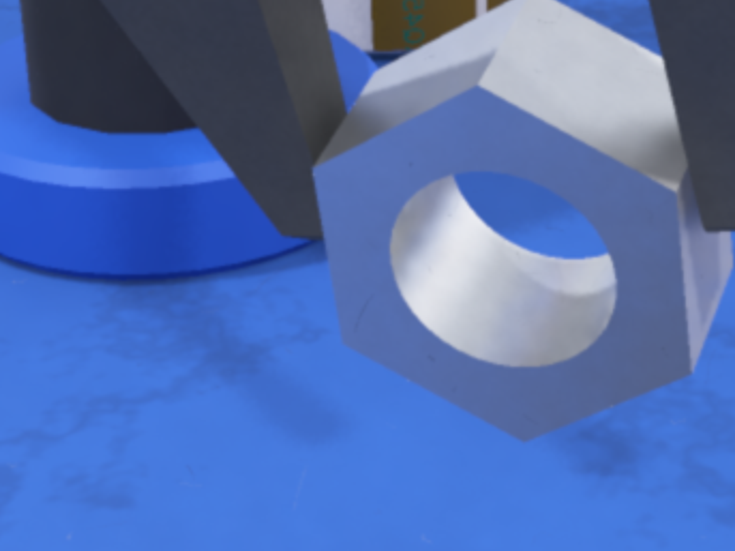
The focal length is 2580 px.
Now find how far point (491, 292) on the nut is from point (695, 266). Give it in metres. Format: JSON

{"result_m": 0.027}

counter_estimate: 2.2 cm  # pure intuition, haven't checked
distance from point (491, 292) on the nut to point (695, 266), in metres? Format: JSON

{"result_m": 0.027}

